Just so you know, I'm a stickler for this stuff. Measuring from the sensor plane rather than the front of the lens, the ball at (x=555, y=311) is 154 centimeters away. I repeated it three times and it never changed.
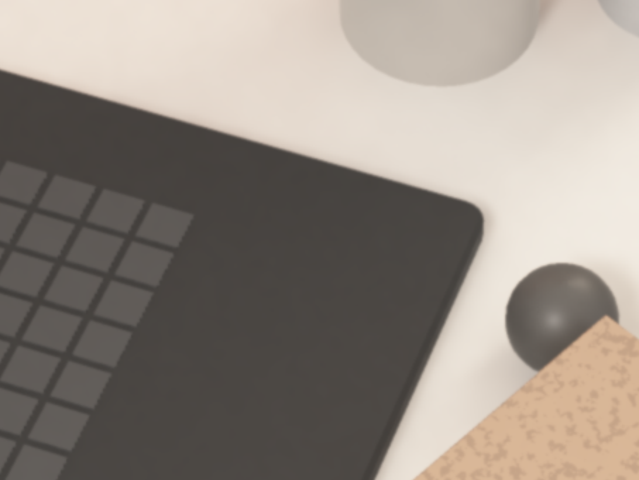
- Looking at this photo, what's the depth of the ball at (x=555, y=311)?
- 154 centimeters.
